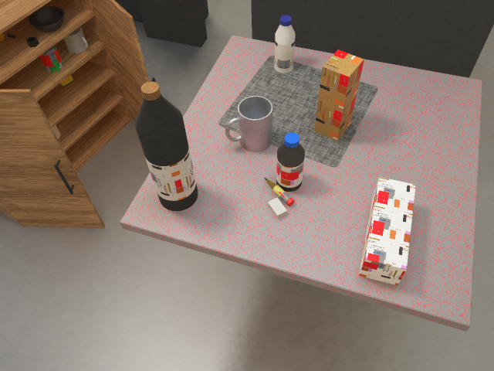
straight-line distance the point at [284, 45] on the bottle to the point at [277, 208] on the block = 18.4 inches.
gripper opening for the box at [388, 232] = 3.1 inches.
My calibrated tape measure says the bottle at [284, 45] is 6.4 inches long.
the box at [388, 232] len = 8.6 inches.
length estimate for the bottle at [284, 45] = 6.4 inches.
